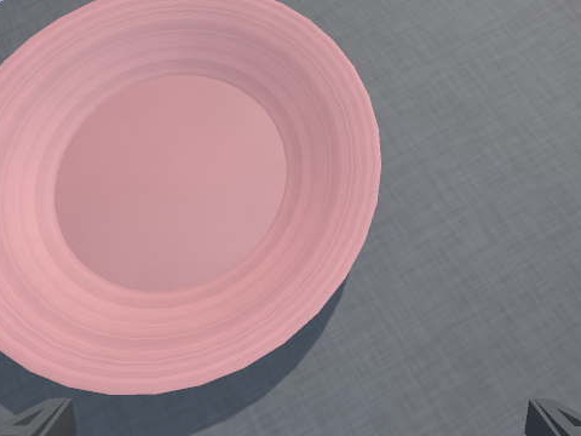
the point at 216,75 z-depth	10.4 in.
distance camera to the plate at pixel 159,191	9.6 in.
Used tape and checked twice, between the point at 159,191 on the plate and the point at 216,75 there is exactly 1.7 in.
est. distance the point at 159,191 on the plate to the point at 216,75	1.7 in.
